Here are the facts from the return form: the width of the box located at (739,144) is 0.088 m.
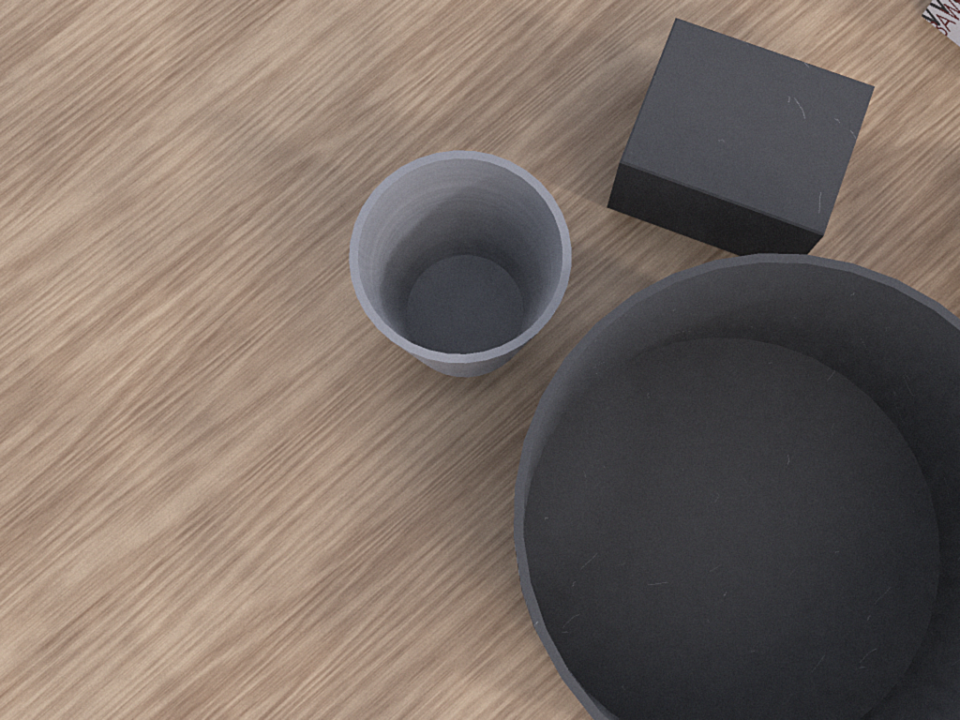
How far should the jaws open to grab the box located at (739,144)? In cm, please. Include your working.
Real size = 8.8 cm (given)
There's nothing to calculate: the width is 8.8 cm.
